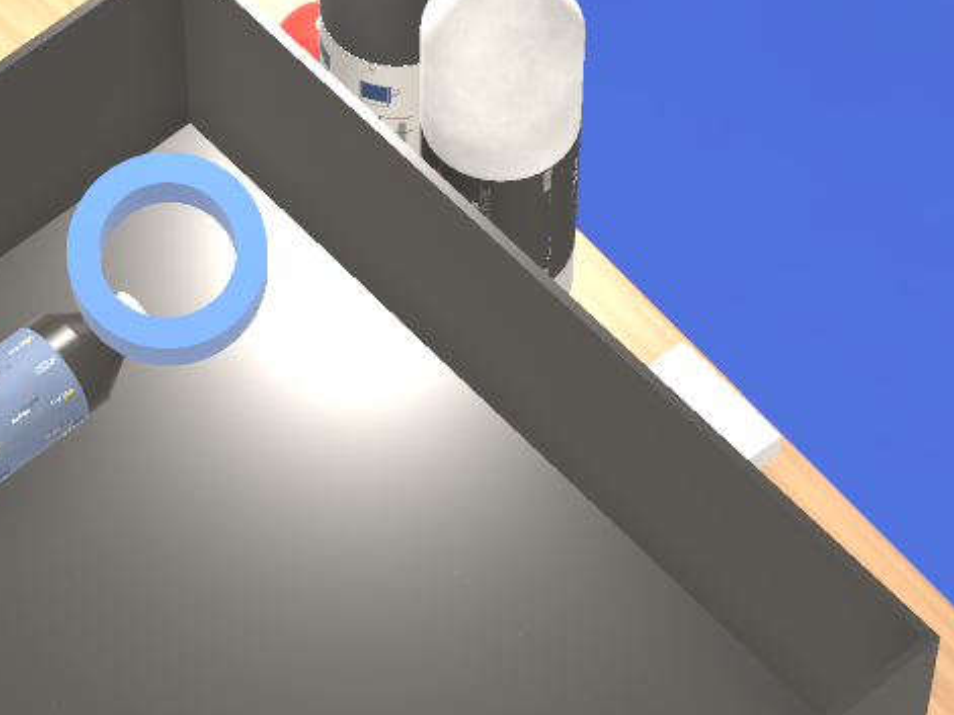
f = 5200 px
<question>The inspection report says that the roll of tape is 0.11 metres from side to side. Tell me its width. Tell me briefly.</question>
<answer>The true width of the roll of tape is 0.11 metres.</answer>
